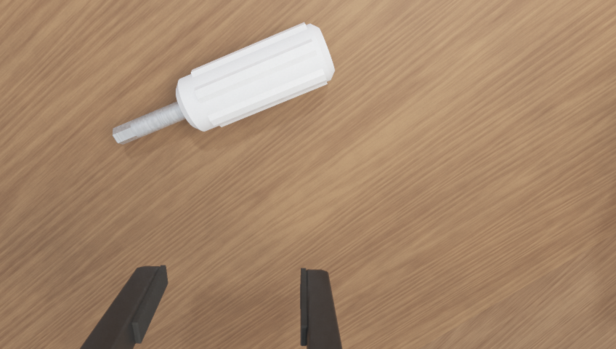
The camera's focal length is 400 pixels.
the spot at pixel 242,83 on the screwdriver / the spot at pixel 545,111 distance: 157 mm
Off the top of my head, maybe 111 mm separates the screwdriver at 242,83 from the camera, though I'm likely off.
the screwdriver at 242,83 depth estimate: 169 mm
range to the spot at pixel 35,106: 194 mm
